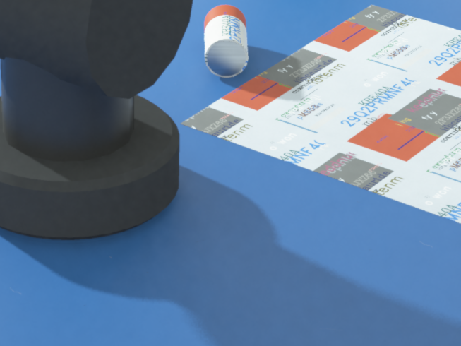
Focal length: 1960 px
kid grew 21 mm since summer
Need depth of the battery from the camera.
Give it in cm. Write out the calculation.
Actual span ≈ 2.5 cm
Edges: (205, 41), (247, 40)
Span in pixels = √((247 − 205)² + (41 − 40)²) = 42 px
Distance from the camera = focal length × actual span ÷ span in pixels = 1960 × 2.5 ÷ 42 = 116.7 cm
